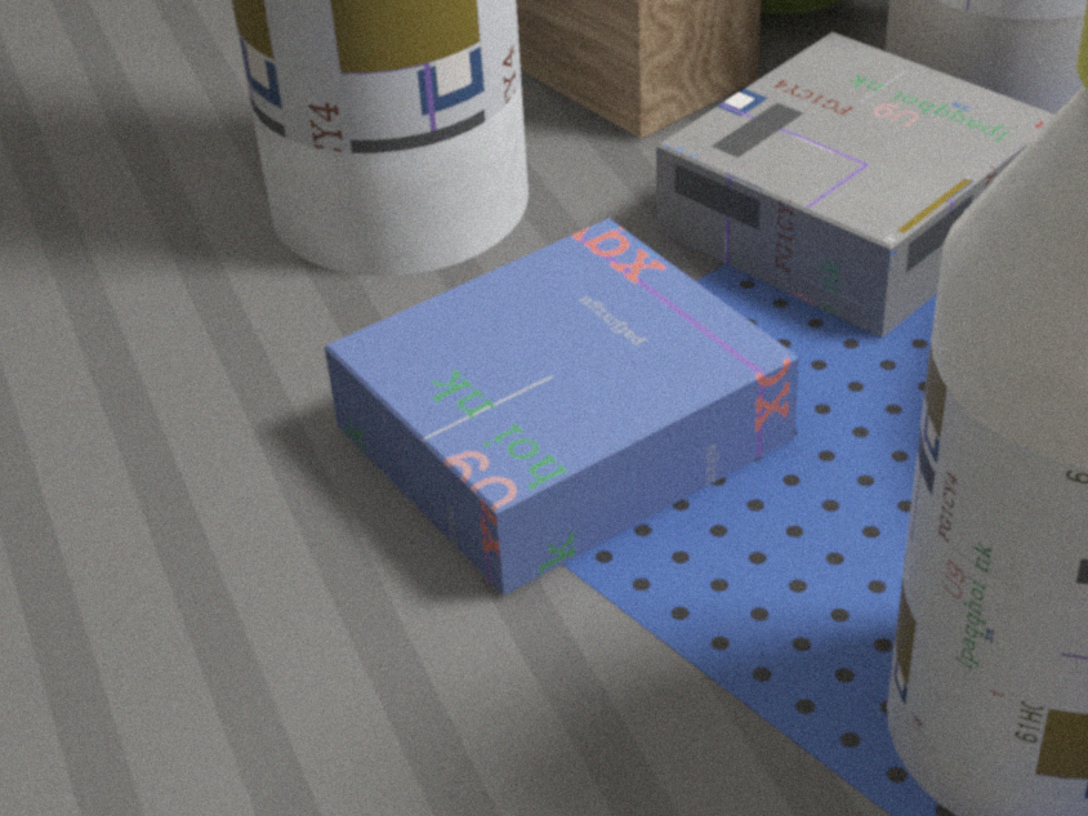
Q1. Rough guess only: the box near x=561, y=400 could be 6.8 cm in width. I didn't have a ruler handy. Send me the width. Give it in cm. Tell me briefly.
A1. Probably around 9.2 cm.

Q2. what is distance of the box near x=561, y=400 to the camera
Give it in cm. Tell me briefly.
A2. Looks like 41 cm.

